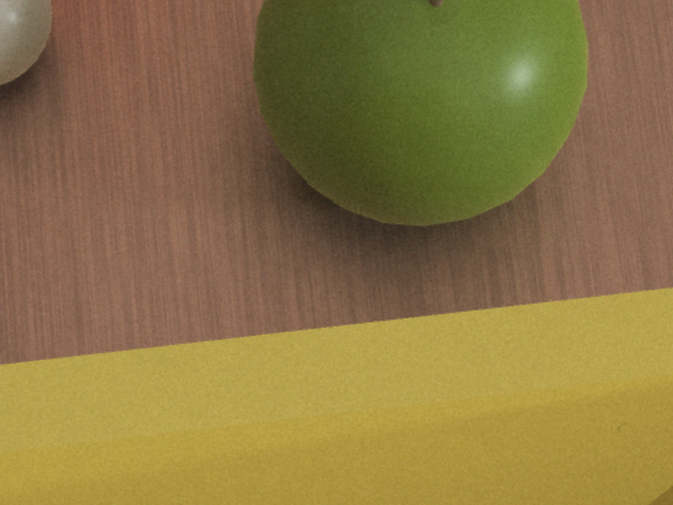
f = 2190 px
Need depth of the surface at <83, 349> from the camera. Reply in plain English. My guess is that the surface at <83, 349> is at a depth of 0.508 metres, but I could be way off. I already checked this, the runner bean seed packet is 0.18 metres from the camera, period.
Seen from the camera, the surface at <83, 349> lies at a depth of 0.457 metres.
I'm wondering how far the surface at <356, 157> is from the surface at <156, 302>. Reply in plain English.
The 3D distance between the surface at <156, 302> and the surface at <356, 157> comes to 0.063 metres.
